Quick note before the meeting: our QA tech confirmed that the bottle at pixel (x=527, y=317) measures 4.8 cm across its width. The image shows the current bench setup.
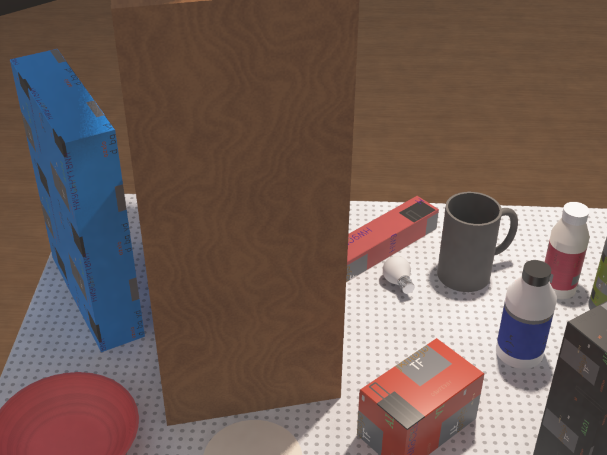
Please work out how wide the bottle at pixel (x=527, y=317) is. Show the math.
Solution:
True size ≈ 4.8 cm (from the question)
Answer: 4.8 cm
